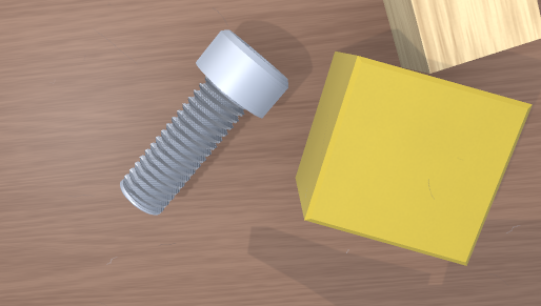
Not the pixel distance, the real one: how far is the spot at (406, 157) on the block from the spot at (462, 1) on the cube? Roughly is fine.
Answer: 5 cm
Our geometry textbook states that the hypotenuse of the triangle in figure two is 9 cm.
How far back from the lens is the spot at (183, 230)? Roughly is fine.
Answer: 21 cm
